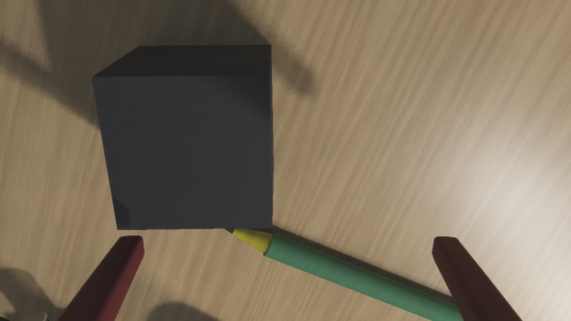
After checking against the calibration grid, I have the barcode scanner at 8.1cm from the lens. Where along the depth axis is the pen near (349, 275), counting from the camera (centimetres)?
19.8
